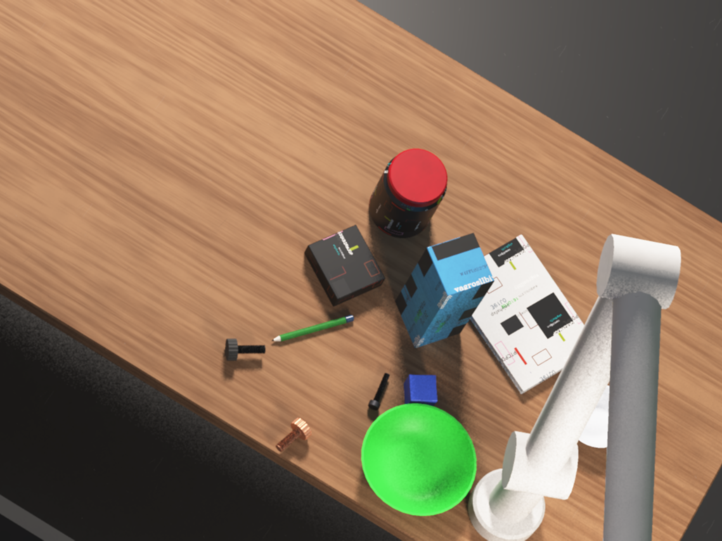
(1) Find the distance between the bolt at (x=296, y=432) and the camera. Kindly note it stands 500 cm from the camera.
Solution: 500 cm
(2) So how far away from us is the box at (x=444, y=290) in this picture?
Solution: 491 cm
